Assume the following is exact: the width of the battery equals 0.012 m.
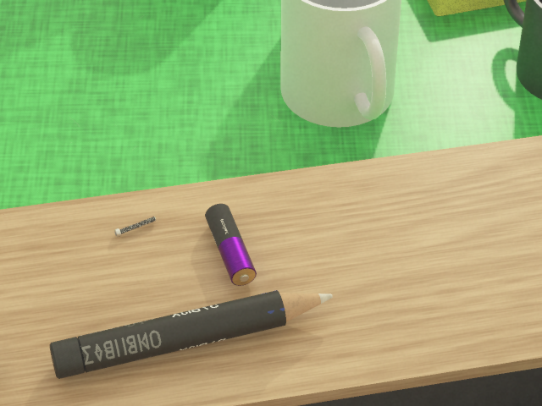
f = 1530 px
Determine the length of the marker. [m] 0.13 m
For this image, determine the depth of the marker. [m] 0.679 m
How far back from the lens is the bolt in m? 0.739 m
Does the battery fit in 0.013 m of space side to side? Yes
